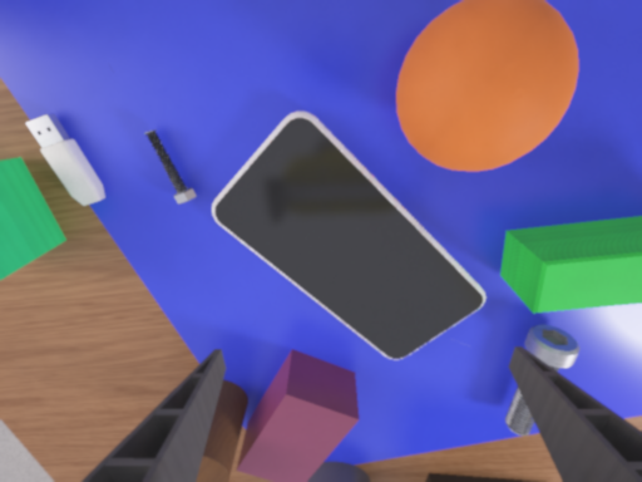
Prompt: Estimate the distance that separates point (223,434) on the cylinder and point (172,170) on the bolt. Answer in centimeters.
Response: 15.8

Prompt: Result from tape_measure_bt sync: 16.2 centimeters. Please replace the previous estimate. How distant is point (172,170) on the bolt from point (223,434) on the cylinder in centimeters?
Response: 16.2

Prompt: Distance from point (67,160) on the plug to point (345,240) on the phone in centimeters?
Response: 14.1

